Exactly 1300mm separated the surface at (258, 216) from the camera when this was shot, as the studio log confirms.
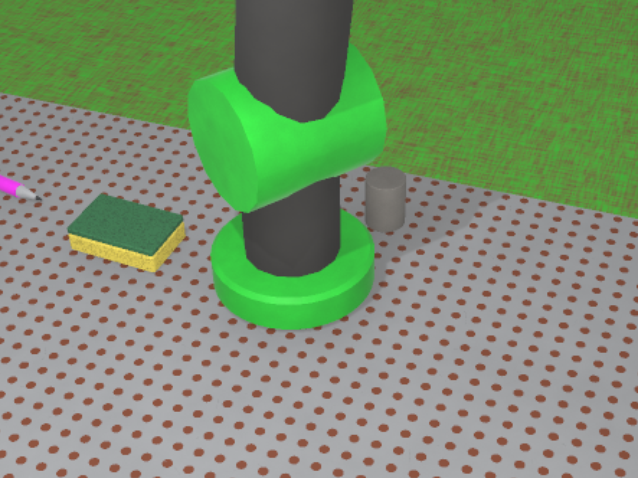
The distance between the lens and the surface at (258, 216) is 1300mm.
